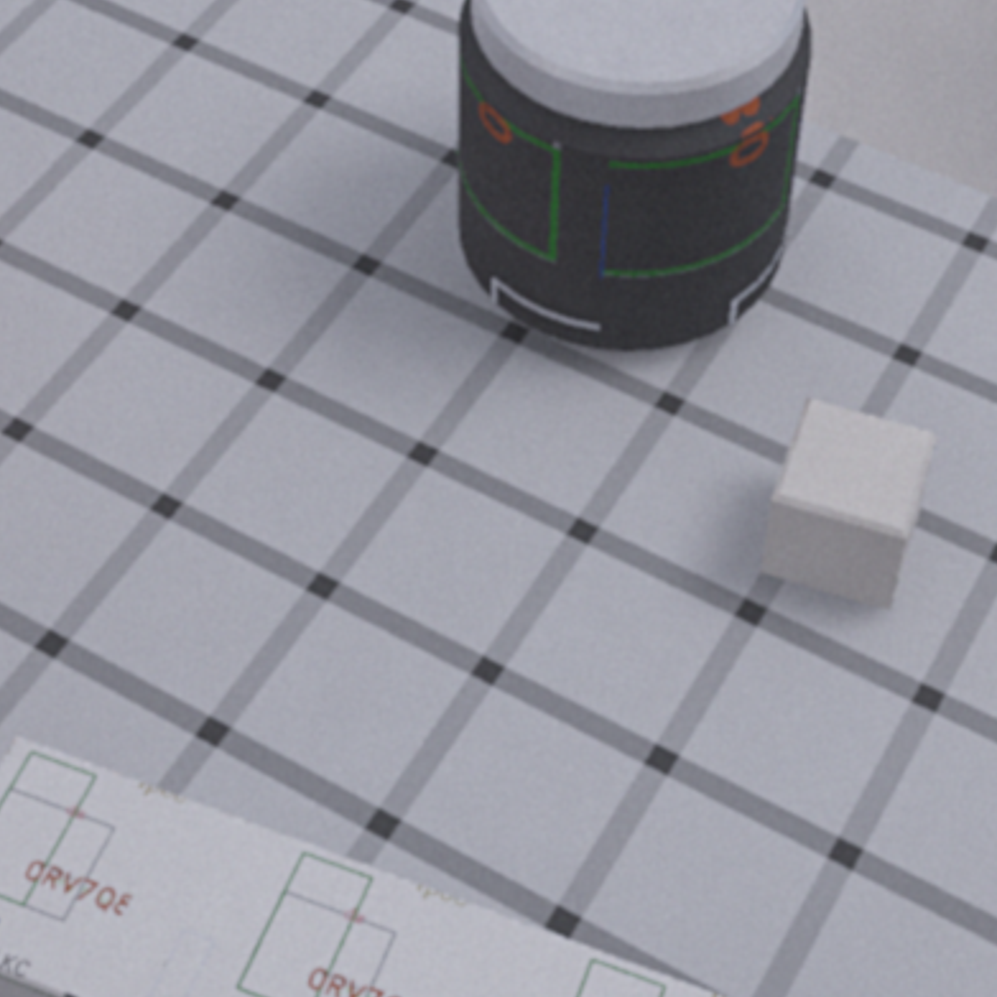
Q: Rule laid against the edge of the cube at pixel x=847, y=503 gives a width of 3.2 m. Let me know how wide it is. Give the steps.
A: 3.2 m can't be right, so I'll go by the picture.
Depth ≈ 58.0 cm
Opposite edges: (778, 483), (913, 522)
Apparent span = √((913 − 778)² + (522 − 483)²) = 141 px
Focal length ≈ 2480 px
Actual span = depth × apparent span / focal length = 58.0 × 141 / 2480 = 3.3 cm
